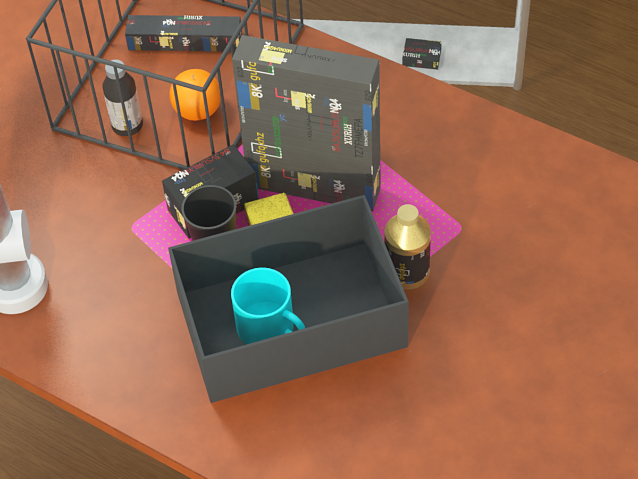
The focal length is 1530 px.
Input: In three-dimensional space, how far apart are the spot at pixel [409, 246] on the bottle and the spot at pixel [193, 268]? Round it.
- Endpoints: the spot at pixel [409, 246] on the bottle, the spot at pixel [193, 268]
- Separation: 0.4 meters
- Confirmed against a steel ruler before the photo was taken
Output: 0.4 meters
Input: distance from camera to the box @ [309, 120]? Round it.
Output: roughly 2.8 meters
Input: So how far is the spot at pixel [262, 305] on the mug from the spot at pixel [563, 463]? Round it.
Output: roughly 0.6 meters
